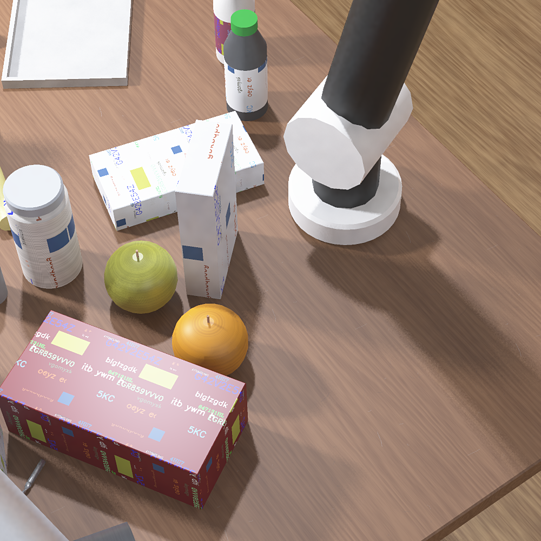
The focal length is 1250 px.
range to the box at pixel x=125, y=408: 1.168 meters.
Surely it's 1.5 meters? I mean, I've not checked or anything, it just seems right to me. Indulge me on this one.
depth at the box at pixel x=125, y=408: 1.168 meters.
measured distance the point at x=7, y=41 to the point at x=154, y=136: 0.27 meters.
